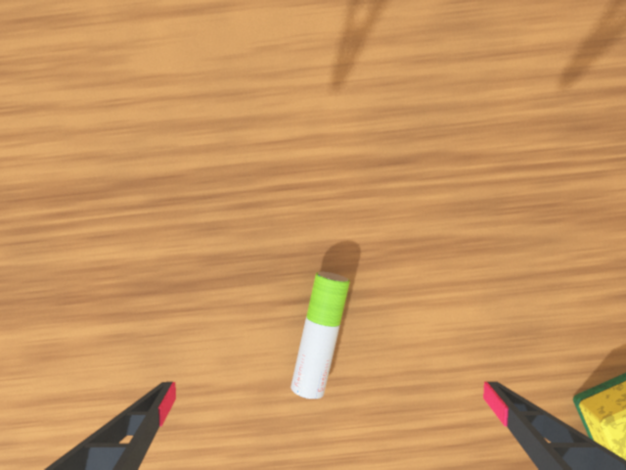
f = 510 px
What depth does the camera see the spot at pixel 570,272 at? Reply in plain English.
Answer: Around 28.1 centimeters.
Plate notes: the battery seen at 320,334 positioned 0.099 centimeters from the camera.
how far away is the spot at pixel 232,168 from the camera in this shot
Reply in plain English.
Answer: I'd say 26.8 centimeters.
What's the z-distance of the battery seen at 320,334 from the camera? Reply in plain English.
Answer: I think there's been a mix-up: it looks like 26.3 centimeters, not 0.099 centimeters.
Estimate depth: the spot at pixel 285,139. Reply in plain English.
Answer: Roughly 26.6 centimeters from the viewpoint.
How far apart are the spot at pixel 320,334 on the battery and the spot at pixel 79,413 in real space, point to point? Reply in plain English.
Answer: About 14.7 centimeters, straight-line.
